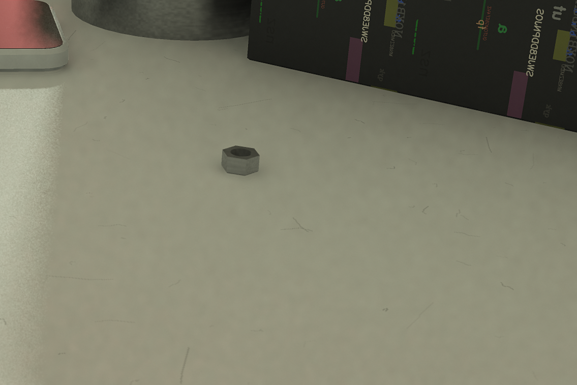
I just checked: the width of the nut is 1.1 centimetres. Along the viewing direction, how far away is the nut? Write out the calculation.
Real size ≈ 1.1 cm (from the question)
Edges: (222, 159), (259, 162)
Size in pixels = √((259 − 222)² + (162 − 159)²) = 37 px
Focal length ≈ 1210 px
Distance = focal length × real size ÷ size in pixels = 1210 × 1.1 ÷ 37 = 36.0 cm
